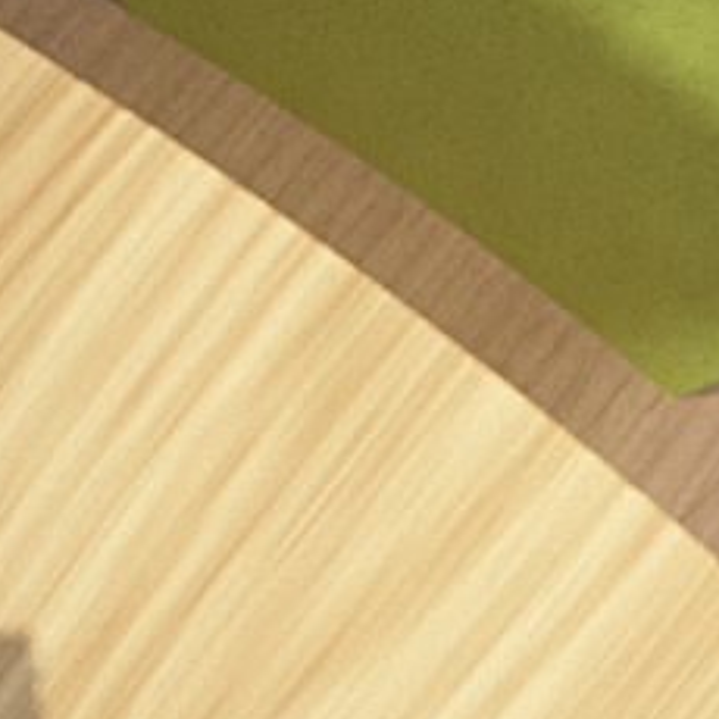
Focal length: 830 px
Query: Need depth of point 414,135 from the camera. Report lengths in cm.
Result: 98.7 centimeters
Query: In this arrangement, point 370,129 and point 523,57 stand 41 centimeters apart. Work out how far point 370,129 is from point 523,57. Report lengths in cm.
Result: 41 centimeters
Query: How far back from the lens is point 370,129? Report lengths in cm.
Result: 106 centimeters
